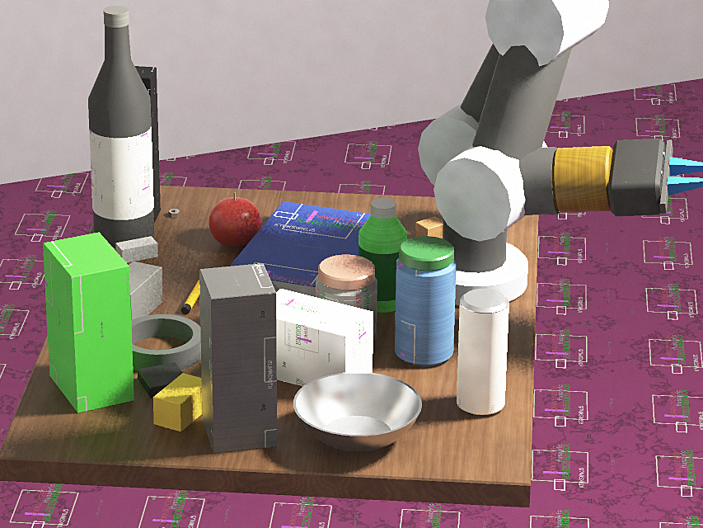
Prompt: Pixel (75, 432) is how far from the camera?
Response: 2.62 m

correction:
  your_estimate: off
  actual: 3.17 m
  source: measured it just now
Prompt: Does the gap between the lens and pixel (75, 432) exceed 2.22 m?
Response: yes

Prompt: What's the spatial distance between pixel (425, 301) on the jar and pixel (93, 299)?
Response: 0.45 m

